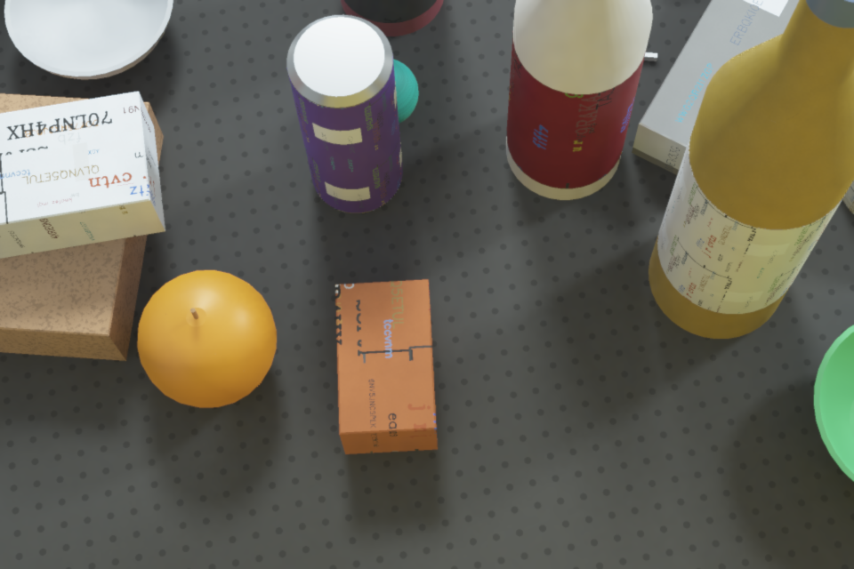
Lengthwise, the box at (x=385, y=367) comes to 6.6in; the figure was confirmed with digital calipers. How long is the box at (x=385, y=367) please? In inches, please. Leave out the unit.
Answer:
6.6
